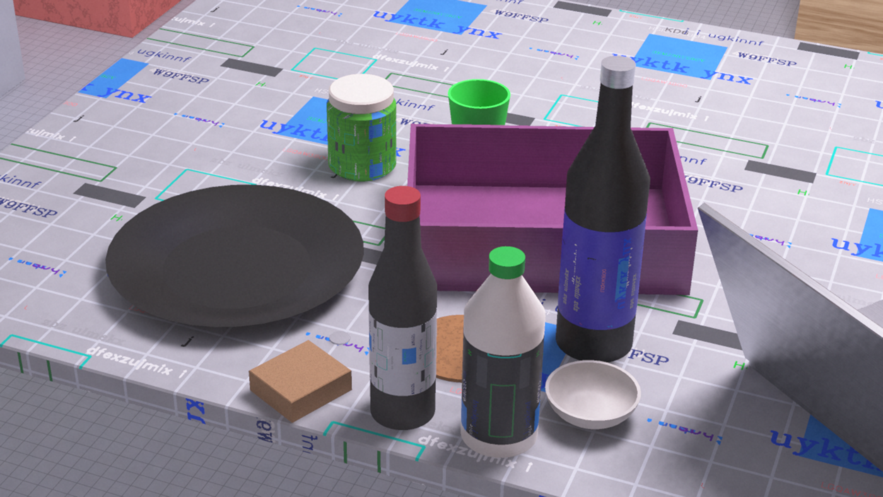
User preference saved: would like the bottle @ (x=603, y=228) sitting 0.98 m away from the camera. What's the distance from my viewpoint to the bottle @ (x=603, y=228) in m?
1.35 m
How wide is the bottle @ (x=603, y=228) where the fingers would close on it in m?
0.08 m
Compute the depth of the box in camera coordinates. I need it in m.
1.37 m
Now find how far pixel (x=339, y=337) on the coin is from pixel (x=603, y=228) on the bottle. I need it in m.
0.29 m
